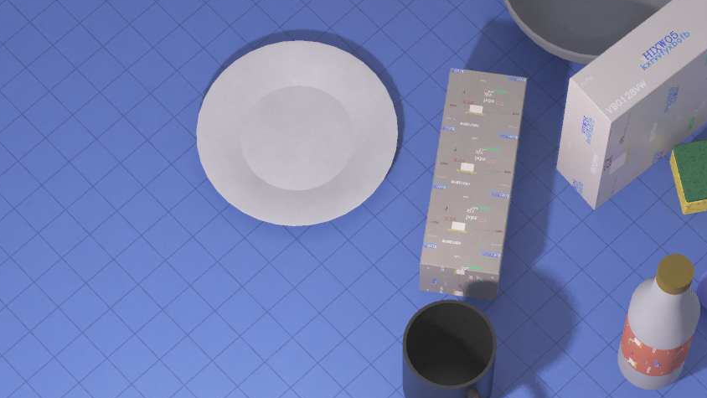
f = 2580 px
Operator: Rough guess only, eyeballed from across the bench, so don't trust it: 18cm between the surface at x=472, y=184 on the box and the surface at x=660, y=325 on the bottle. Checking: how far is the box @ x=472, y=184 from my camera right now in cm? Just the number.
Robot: 233
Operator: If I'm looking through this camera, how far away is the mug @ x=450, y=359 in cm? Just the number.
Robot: 234
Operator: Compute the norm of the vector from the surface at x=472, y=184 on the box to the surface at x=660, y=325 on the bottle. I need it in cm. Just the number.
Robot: 24
